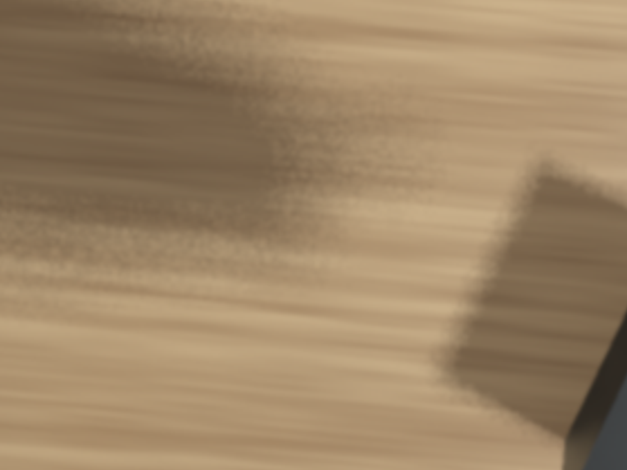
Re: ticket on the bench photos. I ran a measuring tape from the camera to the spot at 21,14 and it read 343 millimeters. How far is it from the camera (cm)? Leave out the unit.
34.3
